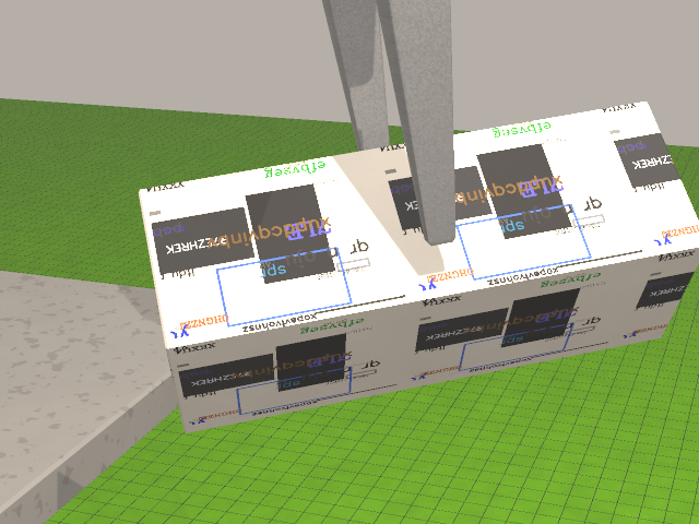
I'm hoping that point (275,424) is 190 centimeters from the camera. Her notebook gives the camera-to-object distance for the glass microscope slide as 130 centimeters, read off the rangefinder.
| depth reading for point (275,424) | 255 centimeters |
